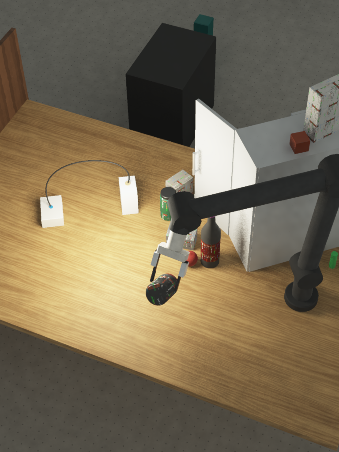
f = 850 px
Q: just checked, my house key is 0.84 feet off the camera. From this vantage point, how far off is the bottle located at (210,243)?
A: 11 feet
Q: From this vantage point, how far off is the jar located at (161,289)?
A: 10 feet
